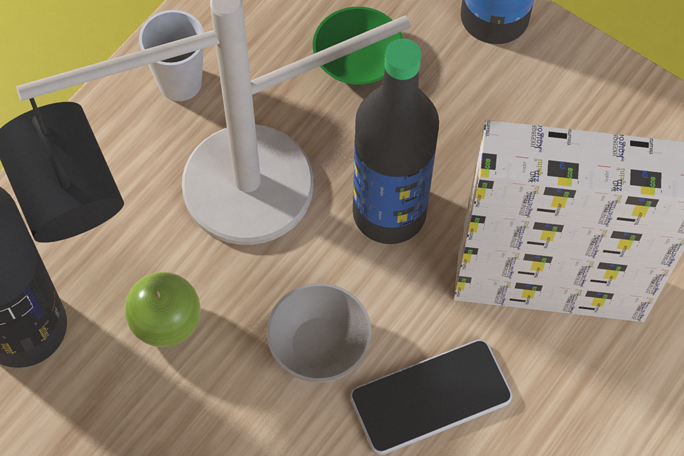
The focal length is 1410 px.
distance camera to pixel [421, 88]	1.5 metres
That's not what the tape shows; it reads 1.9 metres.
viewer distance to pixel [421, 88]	1.9 metres
